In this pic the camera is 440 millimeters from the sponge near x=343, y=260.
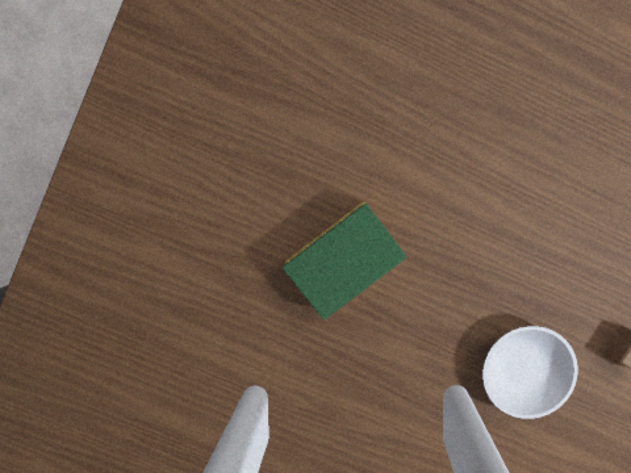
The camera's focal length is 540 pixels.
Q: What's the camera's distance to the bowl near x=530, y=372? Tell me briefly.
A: That's 476 millimeters.
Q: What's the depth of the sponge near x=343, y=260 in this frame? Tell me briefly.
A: From what you told me, 440 millimeters.
